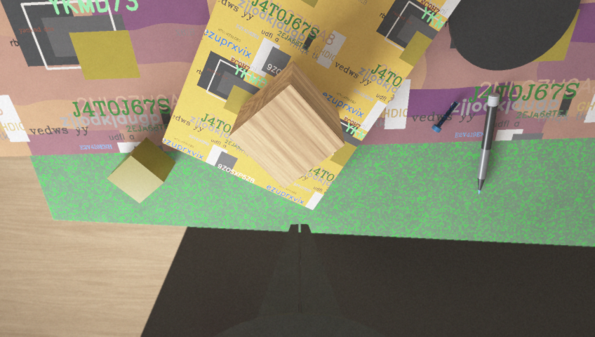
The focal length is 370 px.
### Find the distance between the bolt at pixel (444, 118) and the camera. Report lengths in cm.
Close to 30.1 cm.

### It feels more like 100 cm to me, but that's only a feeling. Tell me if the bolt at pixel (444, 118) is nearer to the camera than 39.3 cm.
yep

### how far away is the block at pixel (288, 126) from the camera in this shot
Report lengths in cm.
22.7 cm, roughly.

